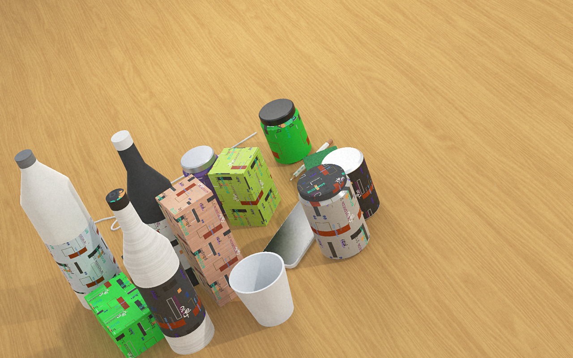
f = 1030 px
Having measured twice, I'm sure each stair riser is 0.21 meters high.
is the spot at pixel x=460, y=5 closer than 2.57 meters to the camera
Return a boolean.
true
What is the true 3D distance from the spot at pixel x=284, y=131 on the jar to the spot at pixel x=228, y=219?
0.19 meters
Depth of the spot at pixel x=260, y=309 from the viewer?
1.58 meters
